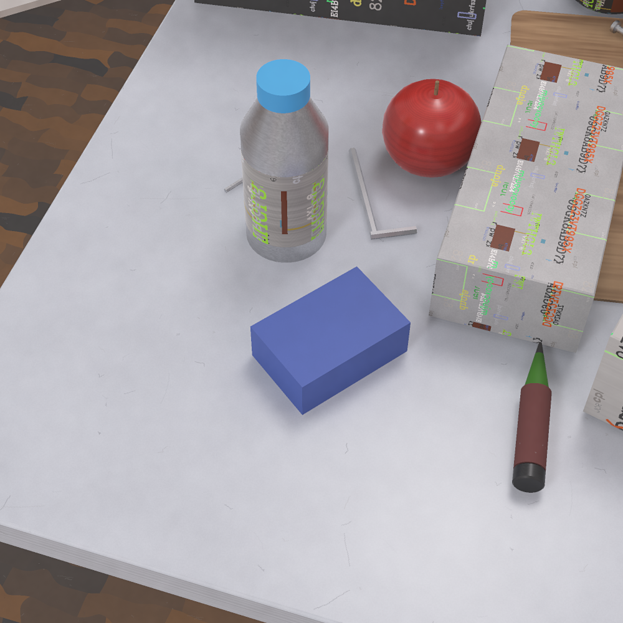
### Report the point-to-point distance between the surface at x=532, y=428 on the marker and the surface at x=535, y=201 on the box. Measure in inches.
It's about 5.4 inches.

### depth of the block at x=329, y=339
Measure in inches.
Roughly 25.8 inches from the viewpoint.

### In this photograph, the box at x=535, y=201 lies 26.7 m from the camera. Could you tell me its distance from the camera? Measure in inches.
Roughly 26.7 inches. The 26.7 m figure must have the wrong number or unit.

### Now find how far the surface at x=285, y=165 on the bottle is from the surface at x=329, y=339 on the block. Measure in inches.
It comes to 4 inches.

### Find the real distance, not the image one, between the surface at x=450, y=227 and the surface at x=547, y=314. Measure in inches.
Around 2.9 inches.

